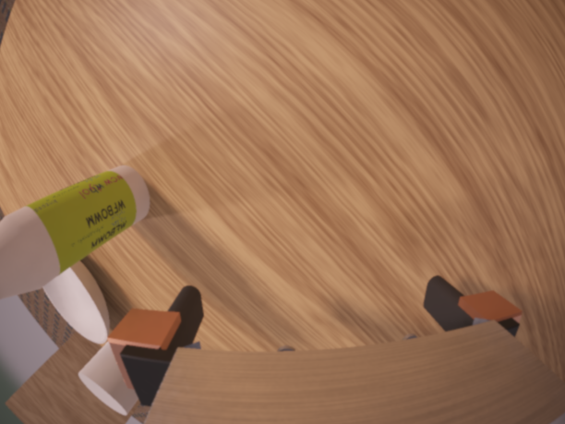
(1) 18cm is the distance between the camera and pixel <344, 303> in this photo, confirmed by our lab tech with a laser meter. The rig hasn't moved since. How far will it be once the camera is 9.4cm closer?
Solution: 8.6cm
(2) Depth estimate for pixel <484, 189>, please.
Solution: 12.7cm
